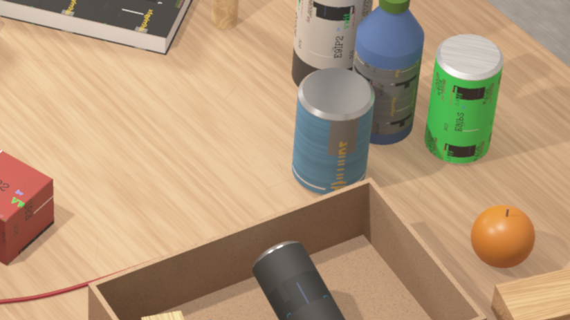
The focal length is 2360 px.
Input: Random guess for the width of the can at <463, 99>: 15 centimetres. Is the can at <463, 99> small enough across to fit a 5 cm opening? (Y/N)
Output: N
